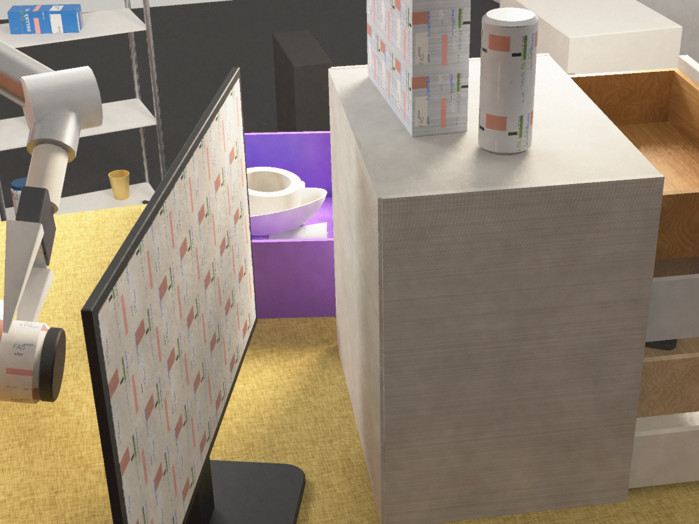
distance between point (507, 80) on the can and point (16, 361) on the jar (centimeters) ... 57.6
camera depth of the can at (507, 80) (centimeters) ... 108.5
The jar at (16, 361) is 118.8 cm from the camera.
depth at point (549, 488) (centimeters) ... 121.8
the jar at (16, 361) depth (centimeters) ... 118.8
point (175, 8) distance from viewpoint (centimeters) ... 597.1
